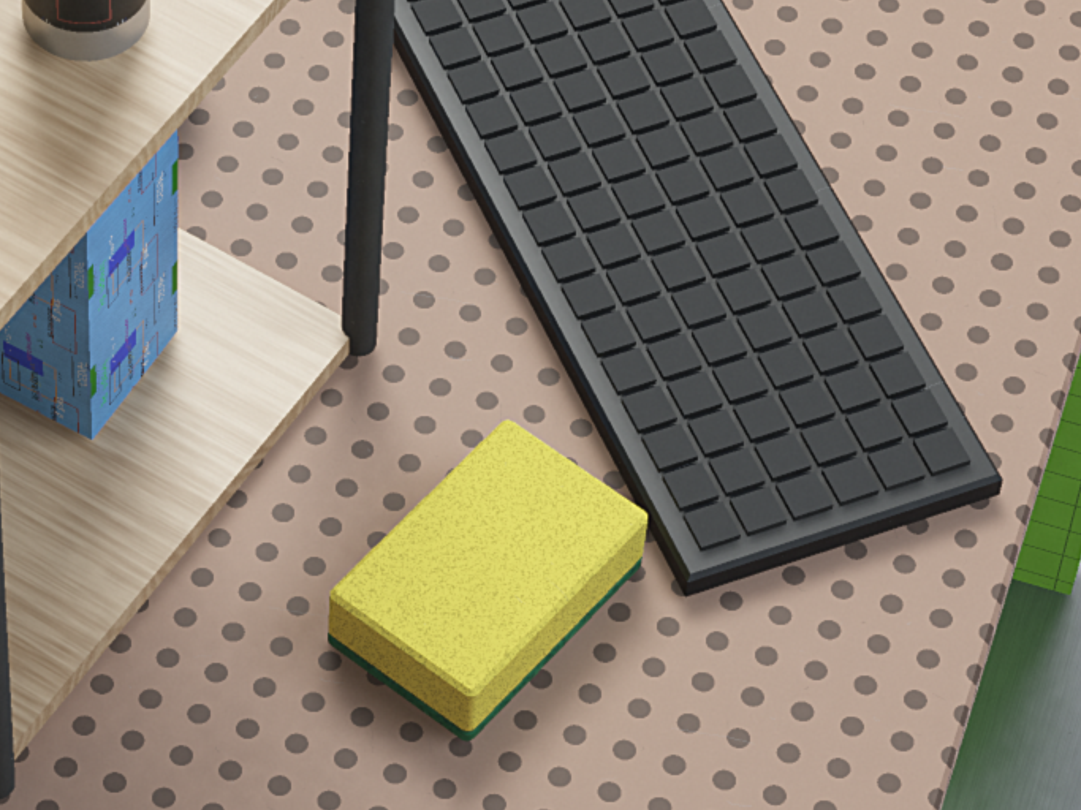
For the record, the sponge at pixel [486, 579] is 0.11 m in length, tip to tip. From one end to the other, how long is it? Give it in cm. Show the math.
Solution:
True size = 11.0 cm (as stated)
No estimate is needed, so the answer is 11.0 cm.
